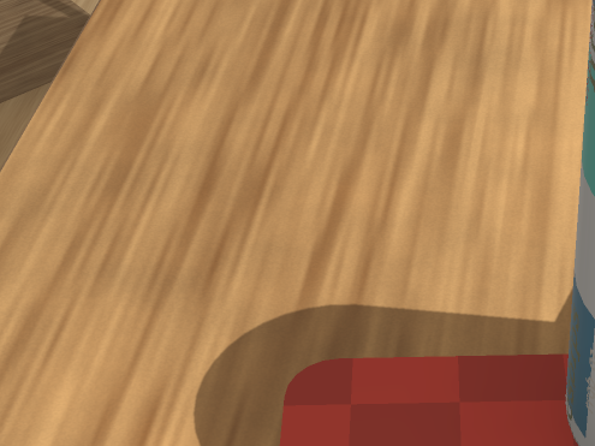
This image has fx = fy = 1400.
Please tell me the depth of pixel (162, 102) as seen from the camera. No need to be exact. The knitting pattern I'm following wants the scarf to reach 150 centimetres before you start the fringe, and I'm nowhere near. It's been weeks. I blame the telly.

46 centimetres

